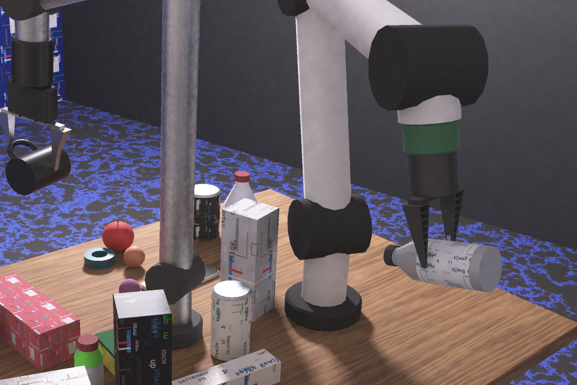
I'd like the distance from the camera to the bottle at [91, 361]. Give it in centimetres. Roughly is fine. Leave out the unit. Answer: 126
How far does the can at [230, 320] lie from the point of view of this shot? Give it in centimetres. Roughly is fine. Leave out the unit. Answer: 136
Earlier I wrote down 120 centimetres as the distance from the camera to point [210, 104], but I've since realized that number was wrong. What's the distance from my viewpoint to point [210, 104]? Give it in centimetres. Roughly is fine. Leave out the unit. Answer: 488
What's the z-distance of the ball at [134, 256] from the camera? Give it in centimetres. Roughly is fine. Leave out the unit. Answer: 168
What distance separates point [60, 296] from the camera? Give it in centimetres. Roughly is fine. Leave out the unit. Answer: 157
